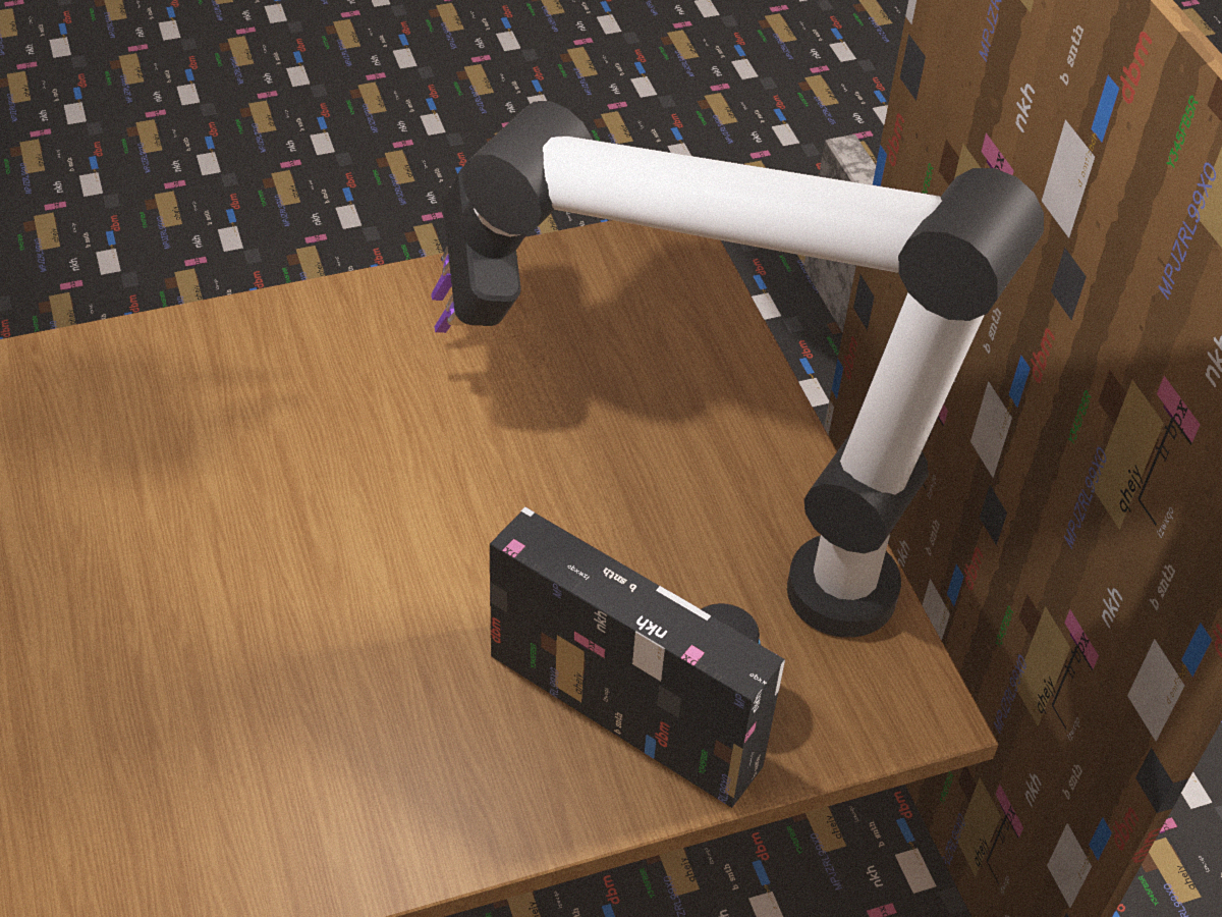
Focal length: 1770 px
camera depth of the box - 157 cm
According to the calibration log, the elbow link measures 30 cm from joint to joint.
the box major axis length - 30 cm
